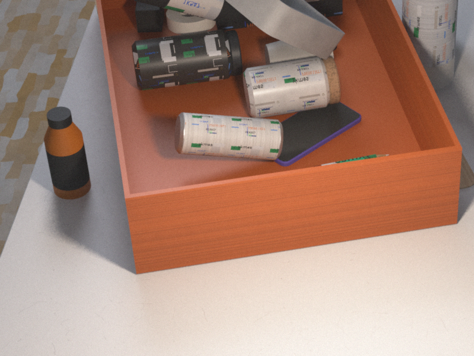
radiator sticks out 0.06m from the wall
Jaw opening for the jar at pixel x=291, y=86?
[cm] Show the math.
Depth ≈ 173.0 cm
Opposite edges: (287, 61), (296, 112)
Apparent size = sqrt((296 - 287)^2 + (112 - 61)^2) = 52 px
Focal length ≈ 1280 px
Actual size = depth * apparent size / focal length = 173.0 * 52 / 1280 = 7.0 cm
